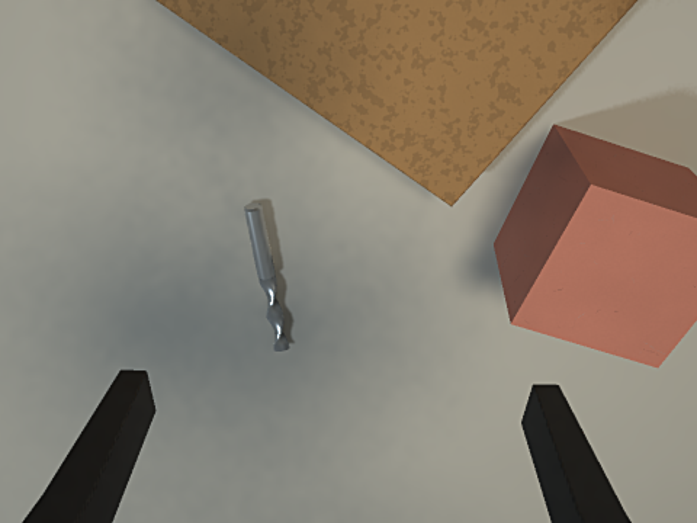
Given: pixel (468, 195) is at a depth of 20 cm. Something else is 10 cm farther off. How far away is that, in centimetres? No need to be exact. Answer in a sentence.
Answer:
That comes to 30 cm.
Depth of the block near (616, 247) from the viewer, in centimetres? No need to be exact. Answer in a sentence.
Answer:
The block near (616, 247) is at a depth of 15 cm.
